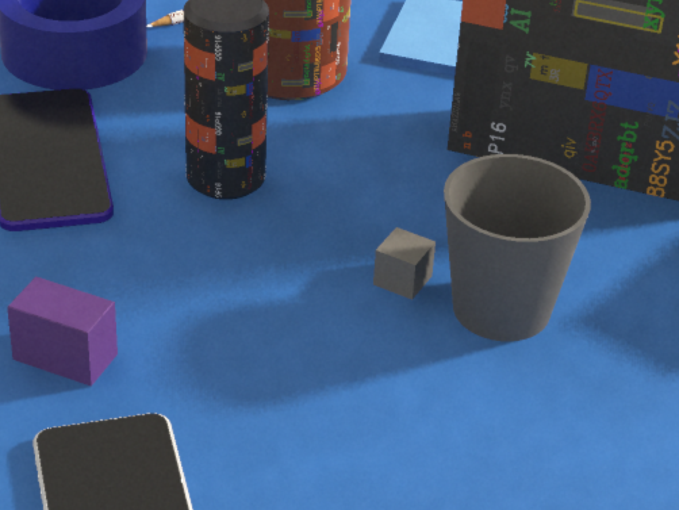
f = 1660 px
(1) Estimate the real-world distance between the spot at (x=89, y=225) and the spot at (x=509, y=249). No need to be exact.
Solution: 29cm.
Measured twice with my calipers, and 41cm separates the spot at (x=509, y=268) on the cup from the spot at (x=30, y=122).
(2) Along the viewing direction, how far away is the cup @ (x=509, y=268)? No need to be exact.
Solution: 103cm.
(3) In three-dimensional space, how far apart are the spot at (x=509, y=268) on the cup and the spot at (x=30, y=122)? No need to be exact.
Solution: 41cm.
